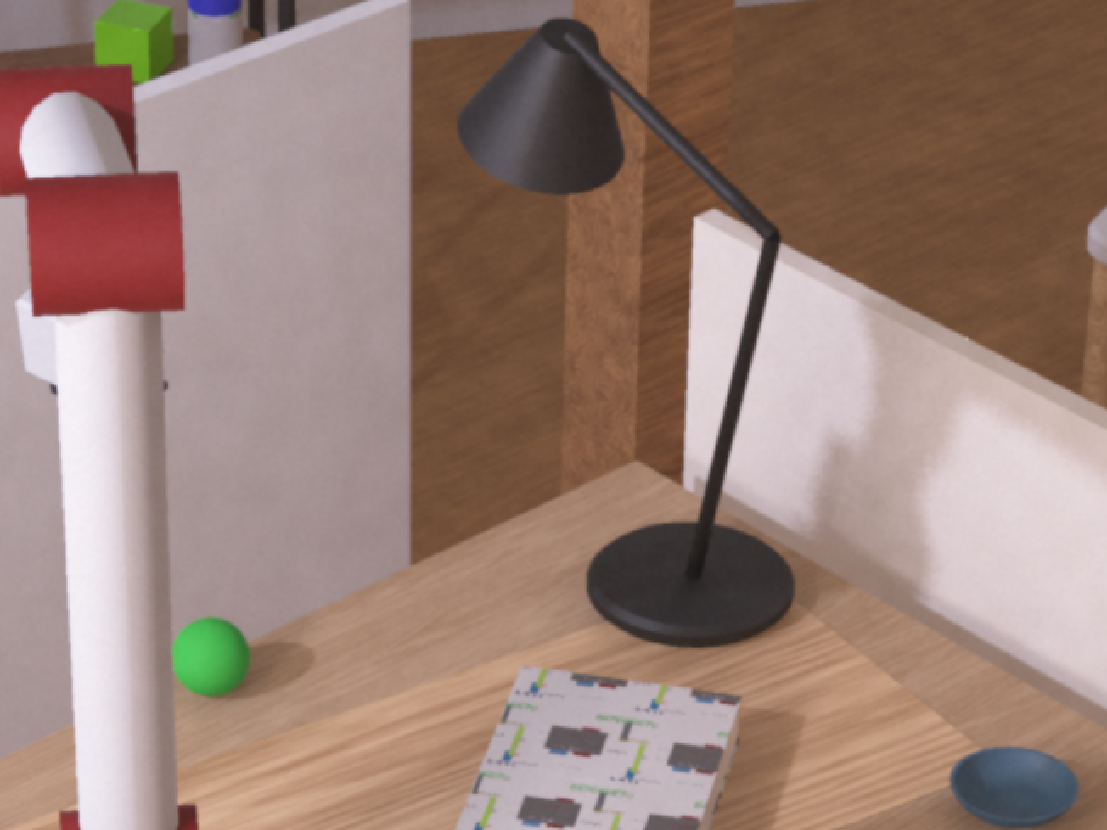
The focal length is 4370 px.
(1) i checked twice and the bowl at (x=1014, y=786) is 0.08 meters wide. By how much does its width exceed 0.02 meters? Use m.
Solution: Going by the figure you gave, it's 0.06 meters.
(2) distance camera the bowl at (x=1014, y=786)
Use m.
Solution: The camera sees the bowl at (x=1014, y=786) at a depth of 2.78 meters.
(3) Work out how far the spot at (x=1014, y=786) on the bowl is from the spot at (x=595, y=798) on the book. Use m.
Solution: Between the spot at (x=1014, y=786) on the bowl and the spot at (x=595, y=798) on the book, the distance is 0.28 meters.
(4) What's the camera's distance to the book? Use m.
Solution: The distance from the camera to the book is 2.71 meters.
